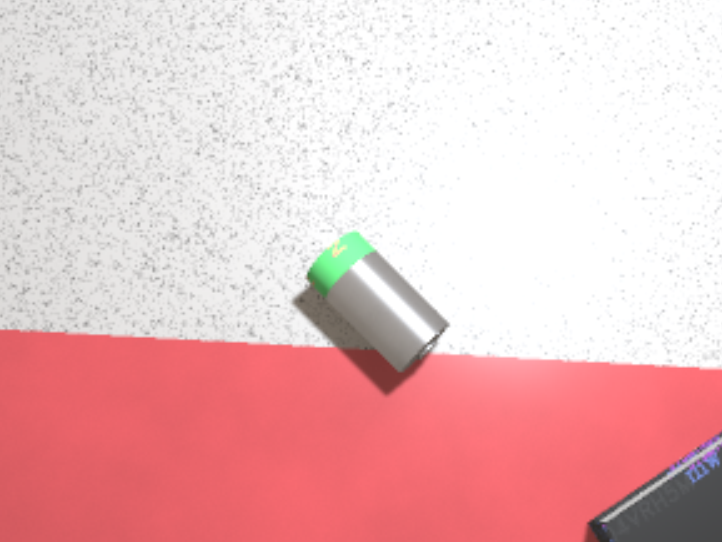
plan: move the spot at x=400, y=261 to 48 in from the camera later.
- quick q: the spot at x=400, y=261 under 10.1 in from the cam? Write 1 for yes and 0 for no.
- 0
